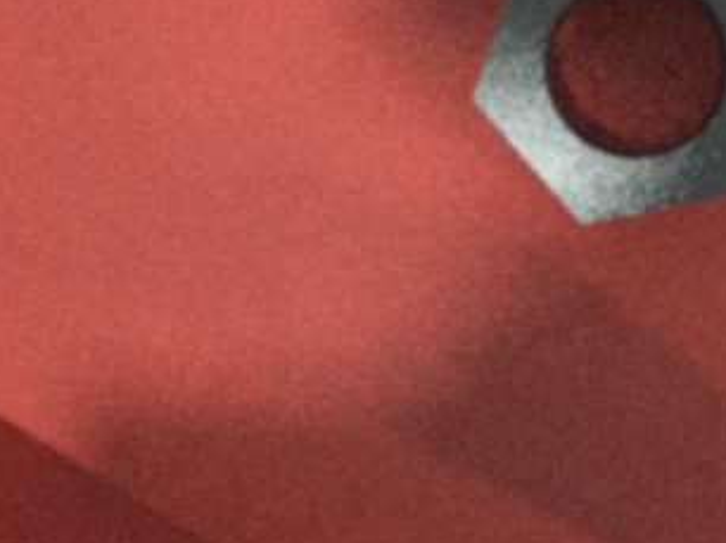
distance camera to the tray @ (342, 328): 16.6 centimetres
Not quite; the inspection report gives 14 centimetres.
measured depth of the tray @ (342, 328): 14 centimetres
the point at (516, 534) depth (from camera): 13.9 centimetres
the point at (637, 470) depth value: 13.6 centimetres
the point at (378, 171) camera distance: 13.7 centimetres
